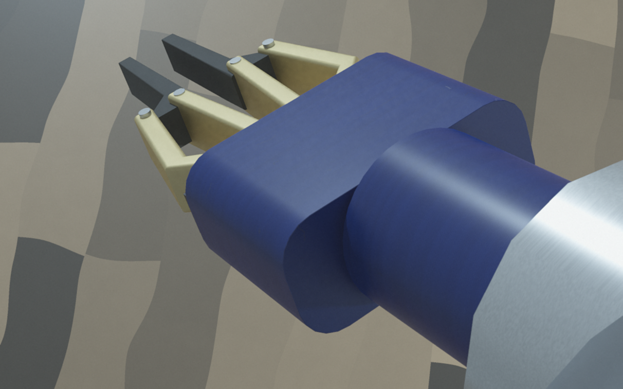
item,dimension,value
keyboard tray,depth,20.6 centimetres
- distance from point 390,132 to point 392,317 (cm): 50.1
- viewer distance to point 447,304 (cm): 28.8
